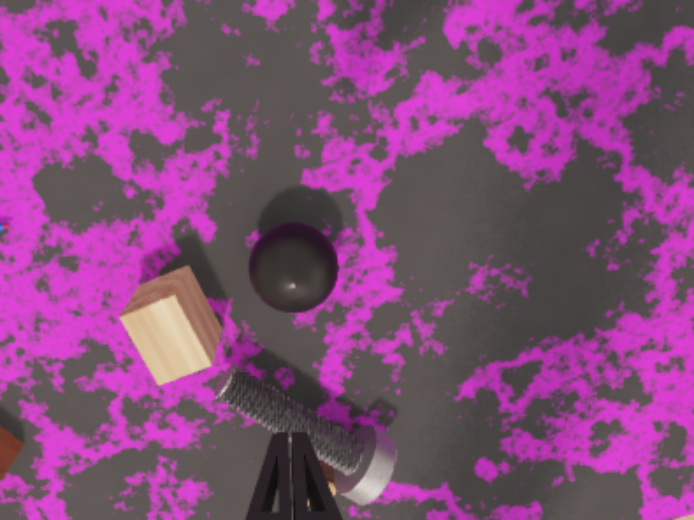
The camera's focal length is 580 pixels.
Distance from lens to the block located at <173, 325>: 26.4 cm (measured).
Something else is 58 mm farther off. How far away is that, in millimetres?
322 mm.
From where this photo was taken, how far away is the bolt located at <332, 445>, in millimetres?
~307 mm.
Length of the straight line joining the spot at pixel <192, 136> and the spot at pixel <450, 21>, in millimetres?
~130 mm.
